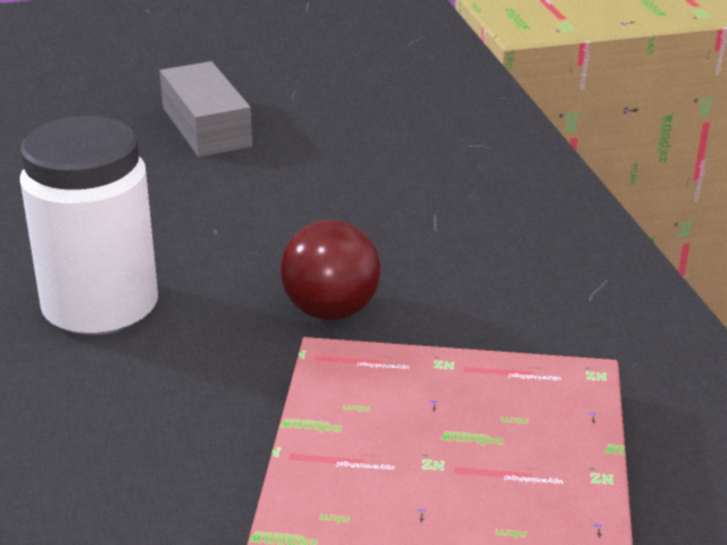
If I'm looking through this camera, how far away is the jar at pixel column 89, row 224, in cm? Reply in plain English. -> Around 67.6 centimetres.
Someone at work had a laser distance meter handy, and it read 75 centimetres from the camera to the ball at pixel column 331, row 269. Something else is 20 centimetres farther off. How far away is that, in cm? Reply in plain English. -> That comes to 95 centimetres.
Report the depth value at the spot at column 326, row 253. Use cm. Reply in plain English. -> The camera is 75.2 centimetres from the spot at column 326, row 253.
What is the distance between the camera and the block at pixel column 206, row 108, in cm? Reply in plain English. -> The depth is 96.3 centimetres.
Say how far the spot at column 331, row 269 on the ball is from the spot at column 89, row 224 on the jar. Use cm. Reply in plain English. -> It comes to 14.1 centimetres.
